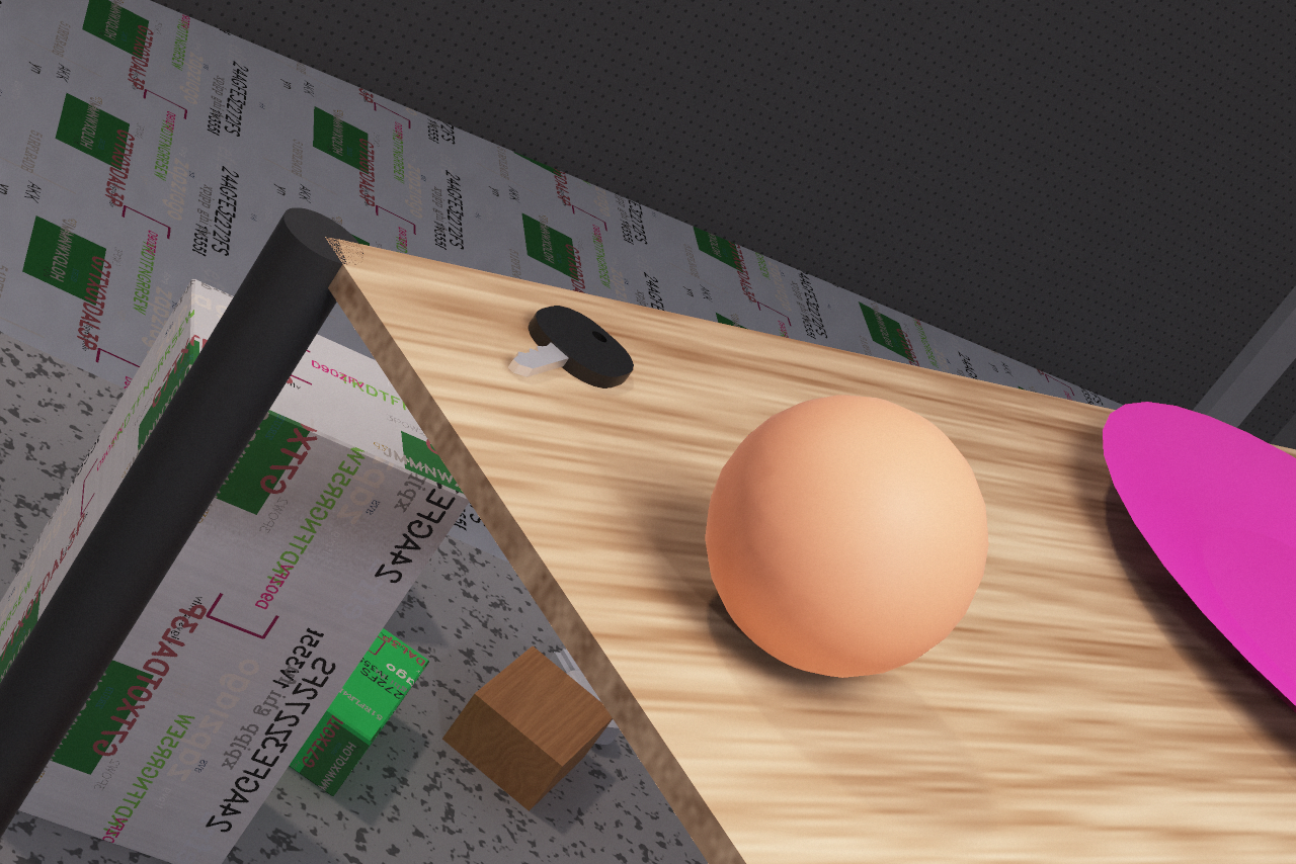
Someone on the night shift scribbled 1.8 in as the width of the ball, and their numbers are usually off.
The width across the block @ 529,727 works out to 1.9 in.
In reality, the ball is 2.2 in wide.
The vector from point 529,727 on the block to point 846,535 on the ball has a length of 20.3 in.
